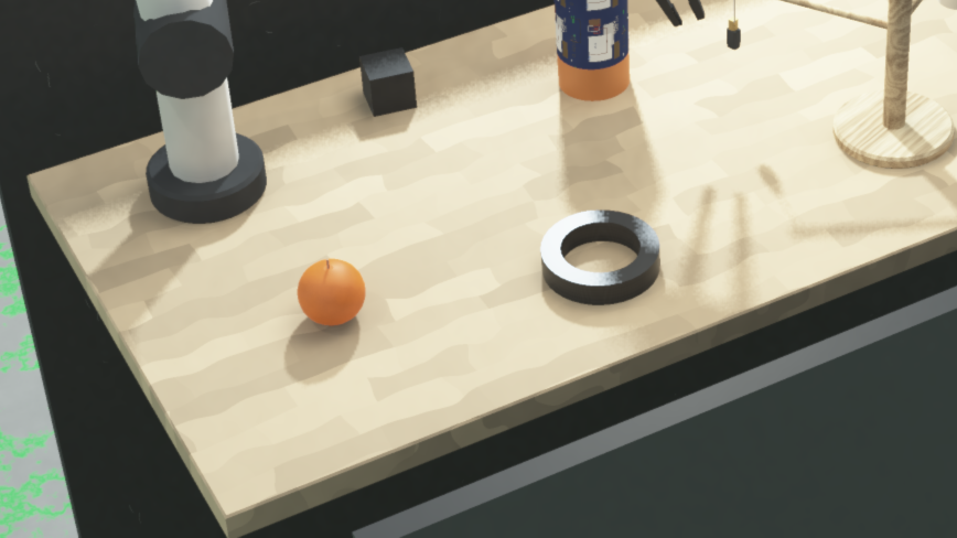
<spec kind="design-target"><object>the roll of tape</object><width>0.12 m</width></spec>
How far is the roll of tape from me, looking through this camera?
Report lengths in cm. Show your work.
Actual size ~ 11.1 cm
Endpoints: (541, 257), (659, 257)
Apparent size = 659 - 541 = 118 px
Focal length ~ 2310 px
Distance = focal length * actual size / apparent size = 2310 * 11.1 / 118 = 217.3 cm
